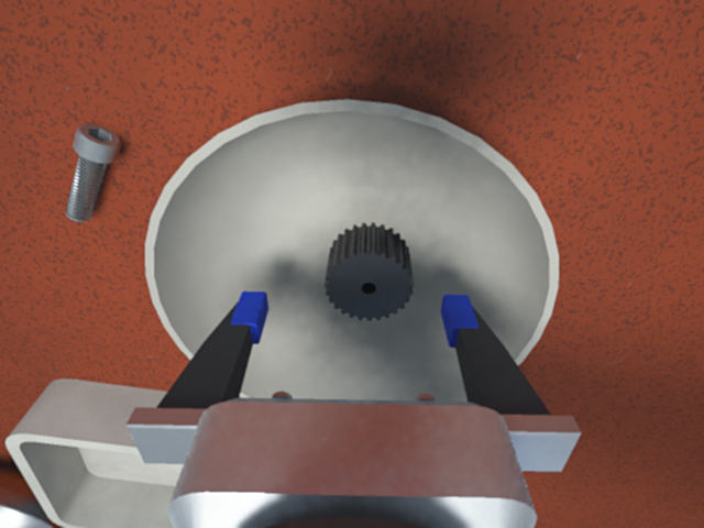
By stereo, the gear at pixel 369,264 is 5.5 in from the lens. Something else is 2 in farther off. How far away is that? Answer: 7.5 in
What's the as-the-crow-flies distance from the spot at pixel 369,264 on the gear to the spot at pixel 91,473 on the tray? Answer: 10 in
